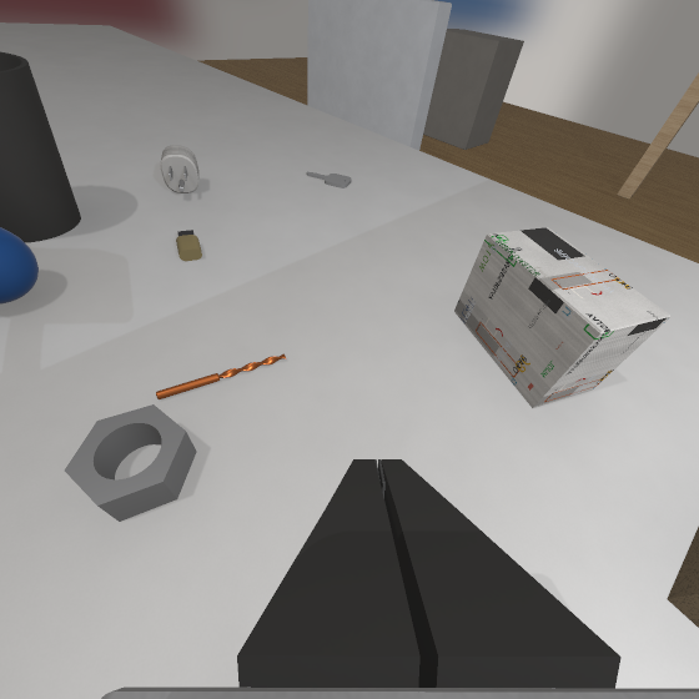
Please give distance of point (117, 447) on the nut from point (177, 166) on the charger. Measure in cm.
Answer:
27.9
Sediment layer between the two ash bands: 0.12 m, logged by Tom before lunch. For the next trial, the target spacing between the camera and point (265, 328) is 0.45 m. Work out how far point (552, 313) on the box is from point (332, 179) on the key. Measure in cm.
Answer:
30.4
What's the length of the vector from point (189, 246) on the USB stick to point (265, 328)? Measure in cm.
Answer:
10.1
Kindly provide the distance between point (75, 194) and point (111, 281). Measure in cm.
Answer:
15.2
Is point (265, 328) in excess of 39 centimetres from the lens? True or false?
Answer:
false
